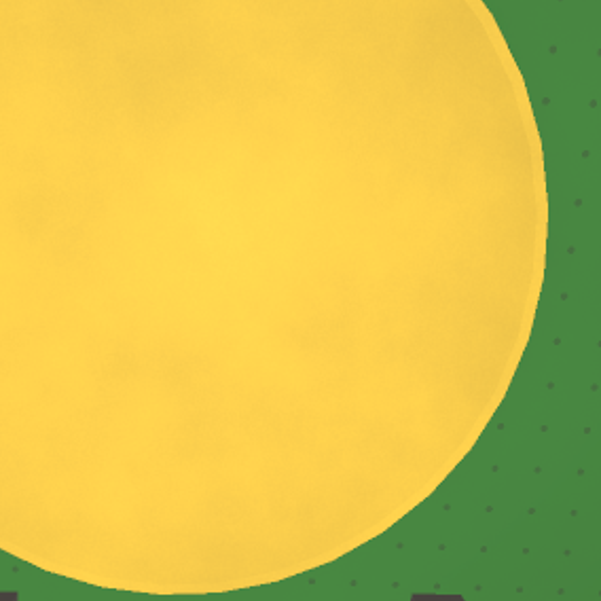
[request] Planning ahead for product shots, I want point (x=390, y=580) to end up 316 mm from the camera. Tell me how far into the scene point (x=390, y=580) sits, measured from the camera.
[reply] 263 mm
